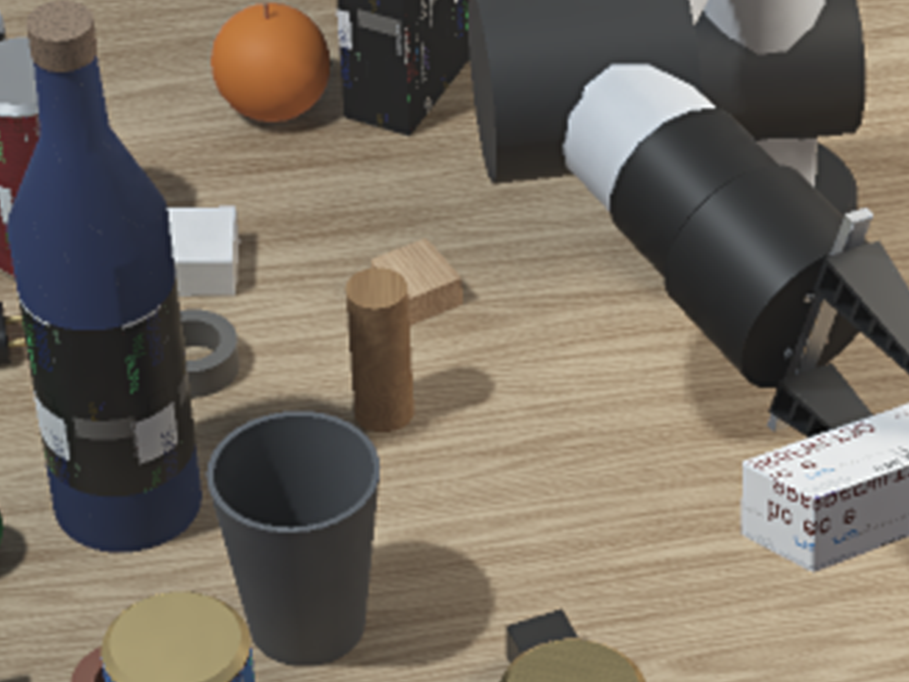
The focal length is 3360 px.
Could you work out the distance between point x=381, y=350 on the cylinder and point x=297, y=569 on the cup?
0.18 meters
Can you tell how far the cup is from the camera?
1.58 meters
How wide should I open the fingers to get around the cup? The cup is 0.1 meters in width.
0.1 meters
